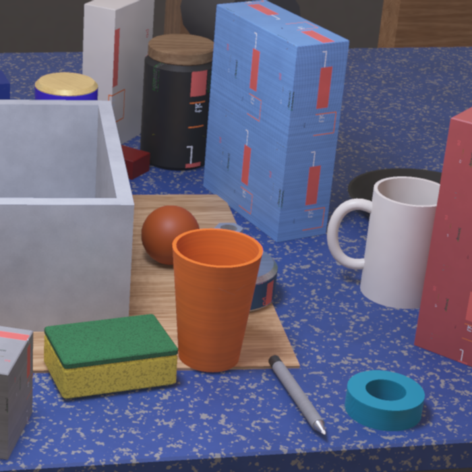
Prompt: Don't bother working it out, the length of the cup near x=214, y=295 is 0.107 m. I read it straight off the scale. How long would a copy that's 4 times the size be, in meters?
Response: 0.428 m

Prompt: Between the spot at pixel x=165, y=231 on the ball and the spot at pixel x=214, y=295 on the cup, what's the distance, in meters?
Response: 0.176 m

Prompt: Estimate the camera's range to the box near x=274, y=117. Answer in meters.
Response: 1.156 m

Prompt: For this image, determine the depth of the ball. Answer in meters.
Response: 1.104 m

